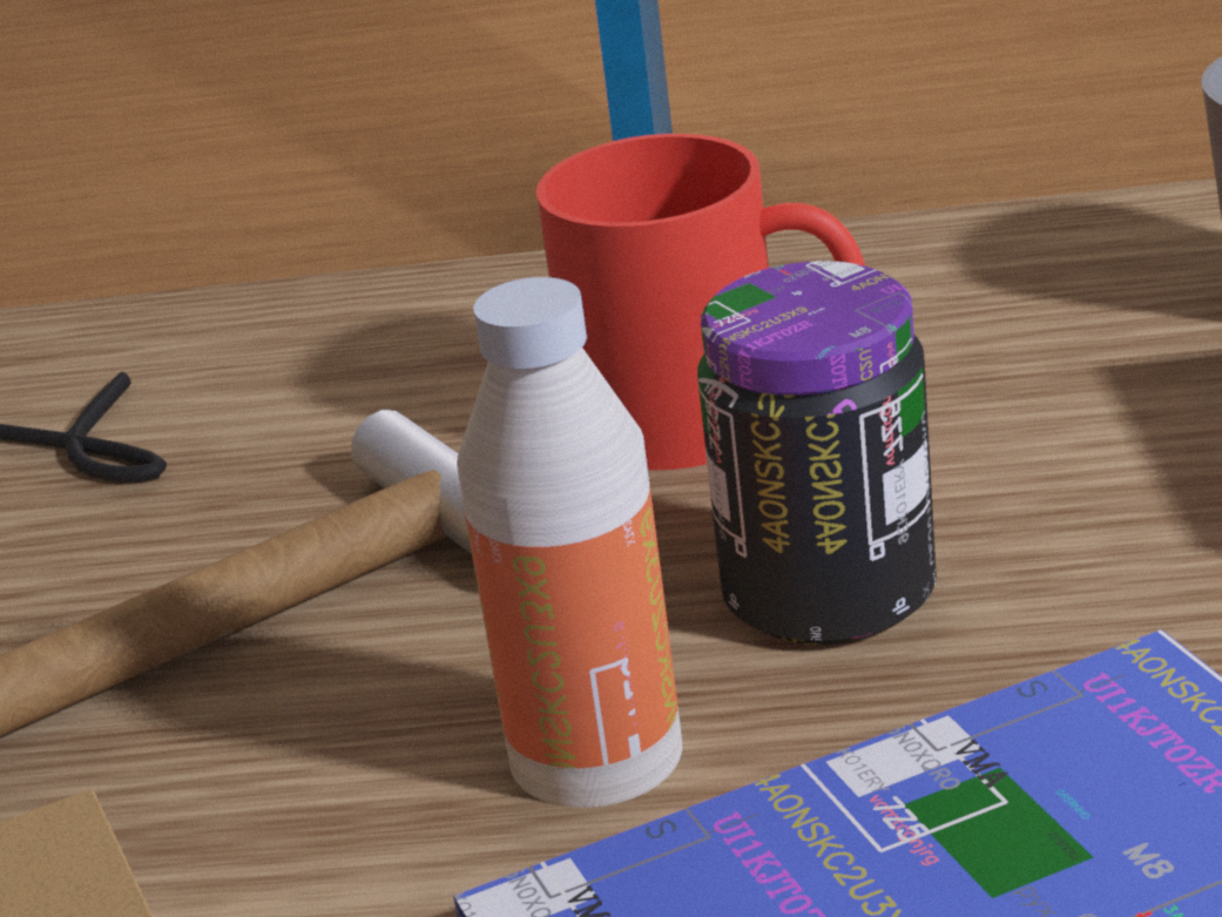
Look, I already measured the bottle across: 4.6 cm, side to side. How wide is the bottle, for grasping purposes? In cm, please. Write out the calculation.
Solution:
Actual size = 4.6 cm (given)
So the width is 4.6 cm.
